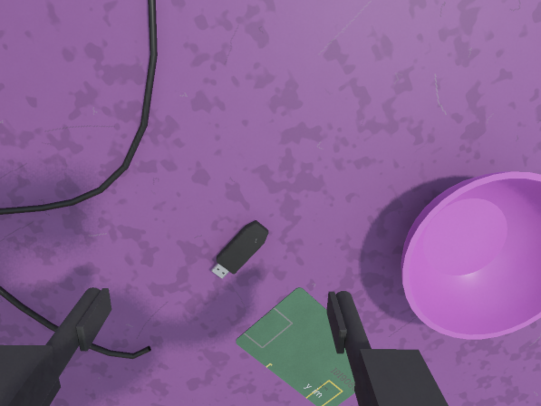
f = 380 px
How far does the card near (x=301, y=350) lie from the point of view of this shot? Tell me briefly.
Close to 23.4cm.
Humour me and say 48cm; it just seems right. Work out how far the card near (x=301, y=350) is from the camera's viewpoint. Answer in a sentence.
The depth is 23.4cm.
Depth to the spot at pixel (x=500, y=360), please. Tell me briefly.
Roughly 24.8cm.
